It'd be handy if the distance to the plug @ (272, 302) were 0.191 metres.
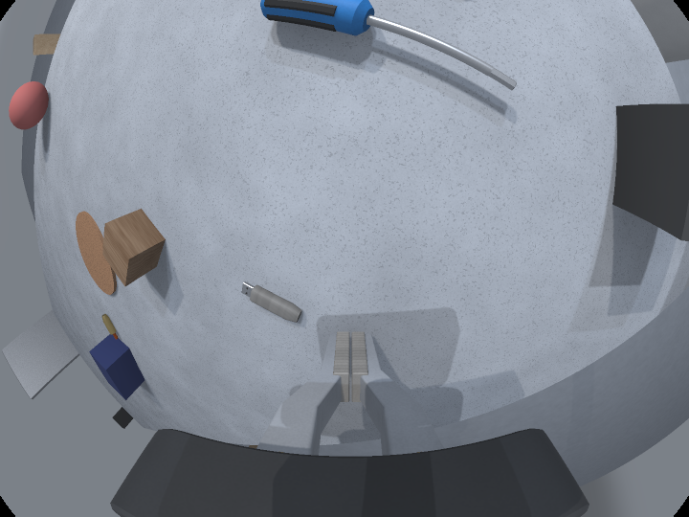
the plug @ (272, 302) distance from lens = 0.133 metres
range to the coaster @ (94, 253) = 0.188 metres
